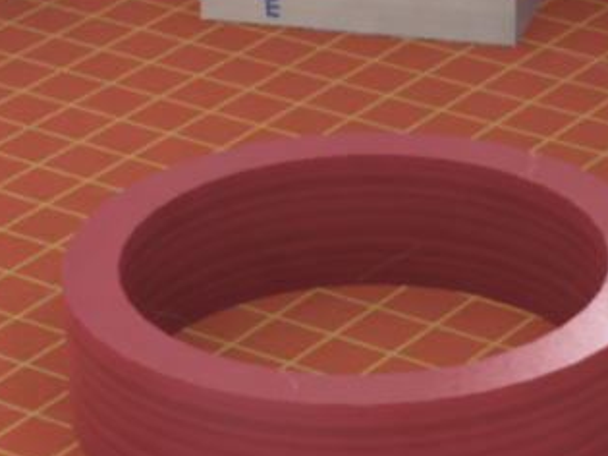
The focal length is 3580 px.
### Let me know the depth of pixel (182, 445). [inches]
20.6 in.

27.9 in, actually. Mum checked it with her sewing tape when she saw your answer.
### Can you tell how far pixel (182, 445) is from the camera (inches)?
27.9 in.

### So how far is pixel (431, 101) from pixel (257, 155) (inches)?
4.4 in.

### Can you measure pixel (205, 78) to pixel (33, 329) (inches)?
5.5 in.

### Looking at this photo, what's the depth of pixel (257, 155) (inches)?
31.3 in.

